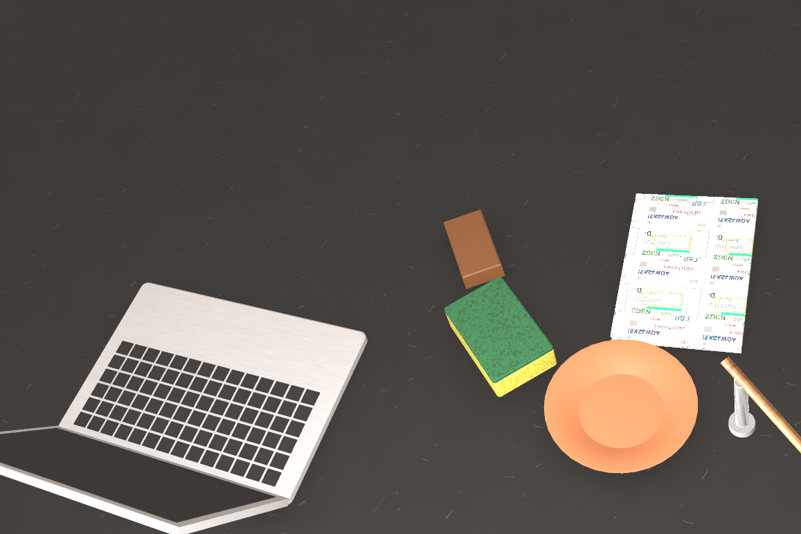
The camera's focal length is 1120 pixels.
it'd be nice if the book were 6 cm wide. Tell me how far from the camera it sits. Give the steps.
Real size: about 12.5 cm
Edge pixels: (623, 263), (749, 277)
Size in the image = sqrt((749 - 623)^2 + (277 - 263)^2) = 127 px
Depth = focal length * real size / size in the image = 1120 * 12.5 / 127 = 110.2 cm
